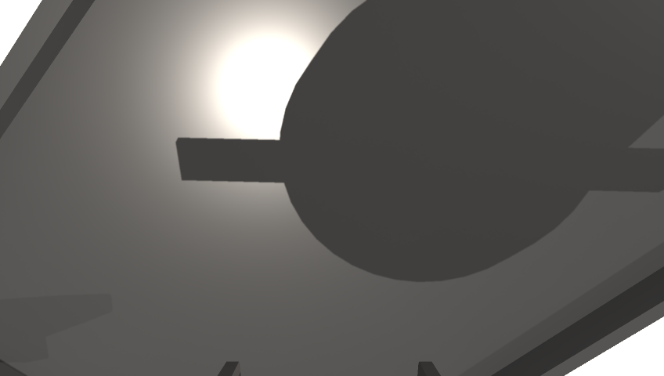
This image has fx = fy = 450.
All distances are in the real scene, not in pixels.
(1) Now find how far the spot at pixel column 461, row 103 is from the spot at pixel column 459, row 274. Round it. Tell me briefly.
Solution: 0.06 m
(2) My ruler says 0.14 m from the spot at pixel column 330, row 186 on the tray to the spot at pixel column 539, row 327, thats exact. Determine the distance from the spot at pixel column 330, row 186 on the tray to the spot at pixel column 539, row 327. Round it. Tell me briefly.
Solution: I get 0.14 m.
